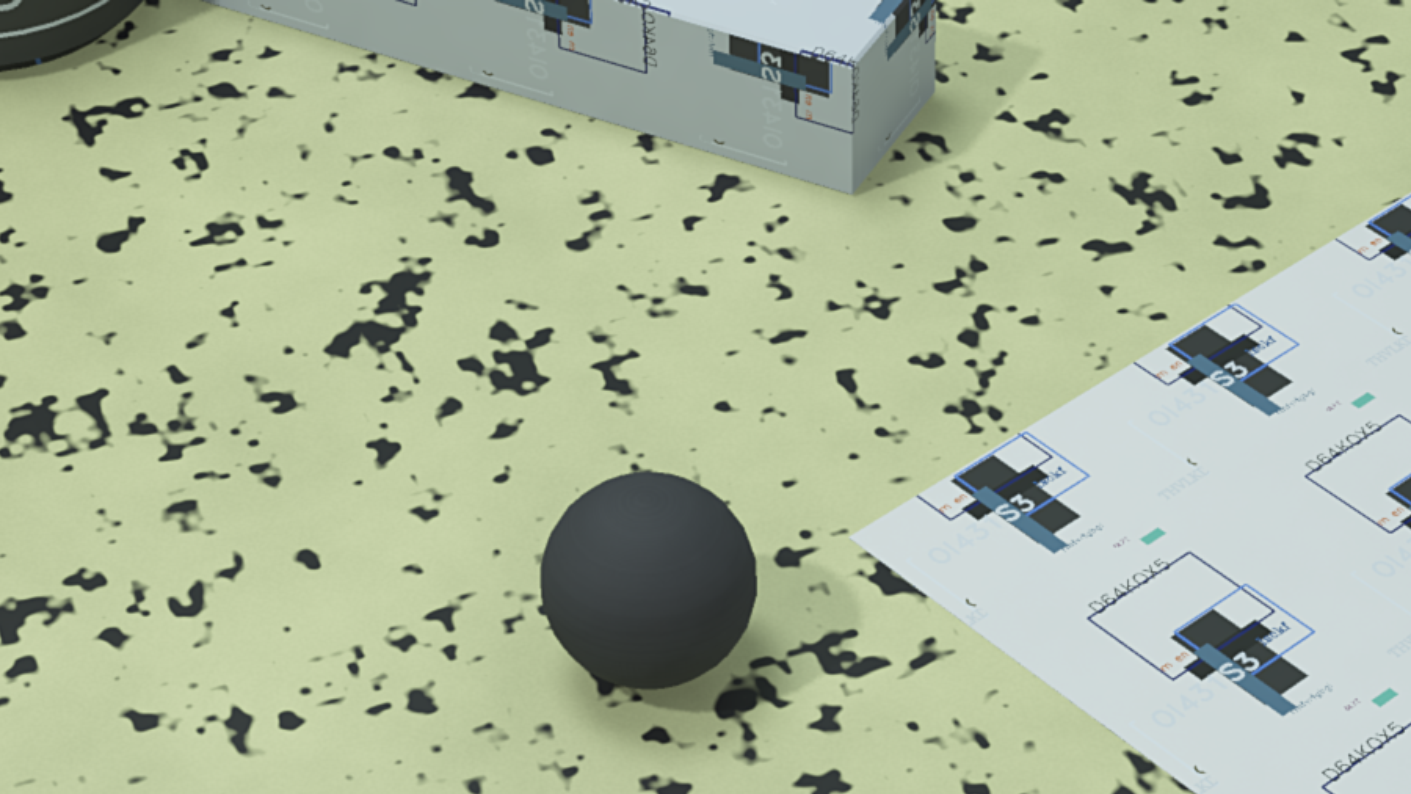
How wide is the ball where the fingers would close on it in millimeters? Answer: 42 millimetres.
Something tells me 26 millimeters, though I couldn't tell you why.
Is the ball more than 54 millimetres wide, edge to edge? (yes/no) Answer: No.
